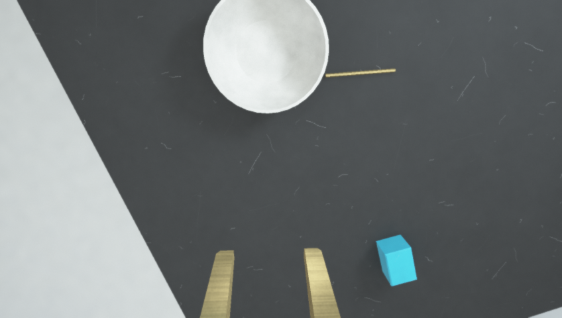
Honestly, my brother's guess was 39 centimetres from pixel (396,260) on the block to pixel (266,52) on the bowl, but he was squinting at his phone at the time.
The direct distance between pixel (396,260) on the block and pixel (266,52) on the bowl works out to 29 centimetres.
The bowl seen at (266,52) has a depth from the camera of 35 centimetres.
